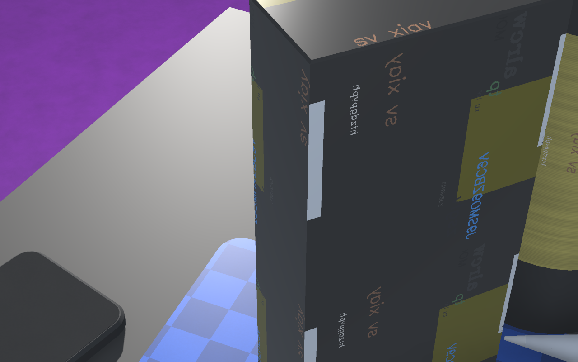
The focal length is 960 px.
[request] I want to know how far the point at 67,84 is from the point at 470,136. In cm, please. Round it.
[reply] approx. 195 cm
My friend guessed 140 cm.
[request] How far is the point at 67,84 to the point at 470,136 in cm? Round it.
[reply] approx. 195 cm
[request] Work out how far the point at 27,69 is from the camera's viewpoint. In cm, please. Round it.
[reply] approx. 221 cm
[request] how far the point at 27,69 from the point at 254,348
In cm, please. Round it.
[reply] approx. 191 cm
